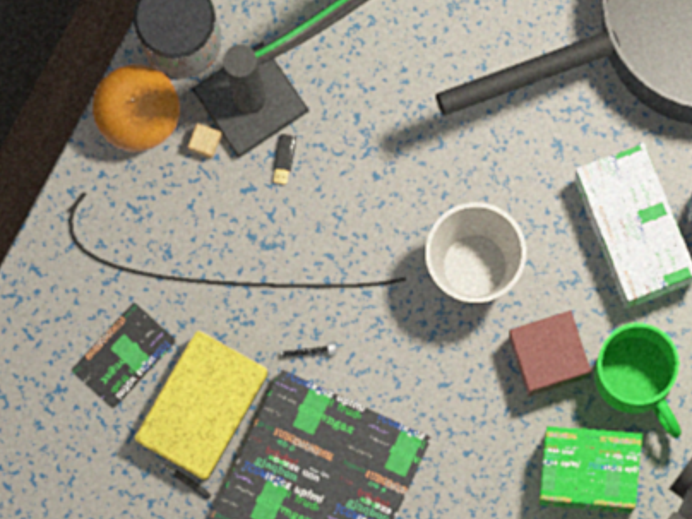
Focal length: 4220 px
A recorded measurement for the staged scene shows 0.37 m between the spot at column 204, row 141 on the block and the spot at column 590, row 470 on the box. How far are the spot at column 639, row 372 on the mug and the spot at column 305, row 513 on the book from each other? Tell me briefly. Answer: Straight line: 0.26 m.
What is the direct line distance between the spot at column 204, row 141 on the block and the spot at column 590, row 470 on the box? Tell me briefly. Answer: Based on your figure, 0.37 m.
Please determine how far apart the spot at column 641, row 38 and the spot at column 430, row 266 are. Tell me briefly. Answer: Straight line: 0.25 m.
